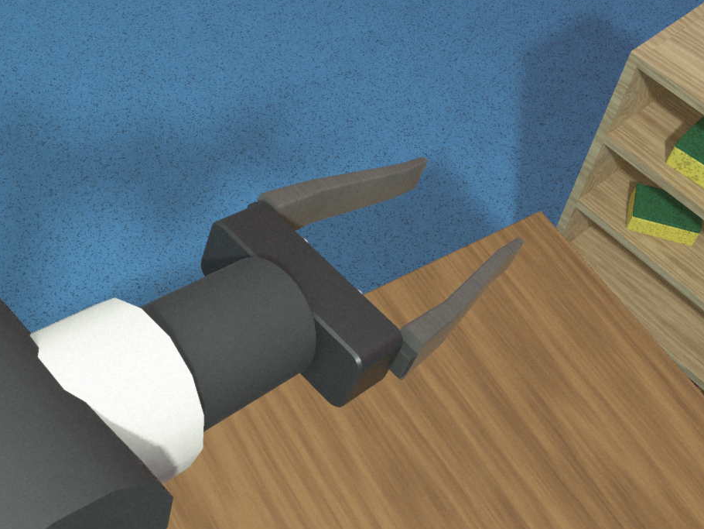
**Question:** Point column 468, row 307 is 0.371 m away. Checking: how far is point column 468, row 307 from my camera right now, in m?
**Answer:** 0.371 m

